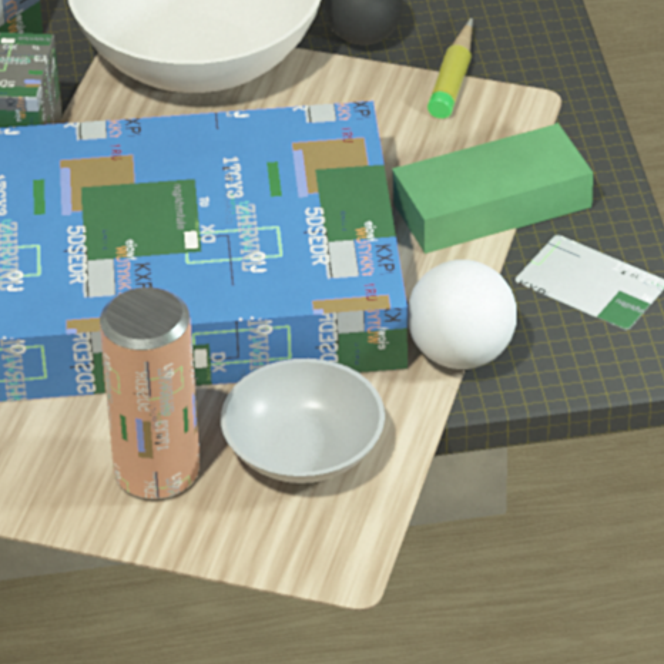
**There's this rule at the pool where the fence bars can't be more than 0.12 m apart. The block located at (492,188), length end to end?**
About 0.13 m.

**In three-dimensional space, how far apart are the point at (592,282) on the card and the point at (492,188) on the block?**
About 0.09 m.

